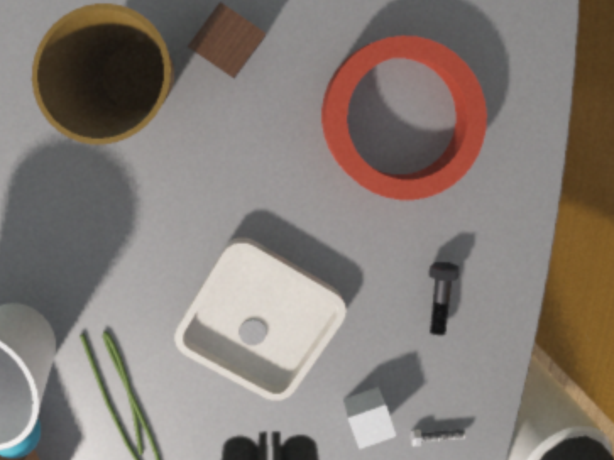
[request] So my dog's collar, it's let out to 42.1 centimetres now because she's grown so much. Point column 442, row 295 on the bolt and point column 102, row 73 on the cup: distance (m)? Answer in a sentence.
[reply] The segment joining point column 442, row 295 on the bolt and point column 102, row 73 on the cup has a length of 0.264 metres.
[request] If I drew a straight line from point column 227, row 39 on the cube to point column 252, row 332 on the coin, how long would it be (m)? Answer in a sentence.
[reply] The distance from point column 227, row 39 on the cube to point column 252, row 332 on the coin is 0.193 metres.
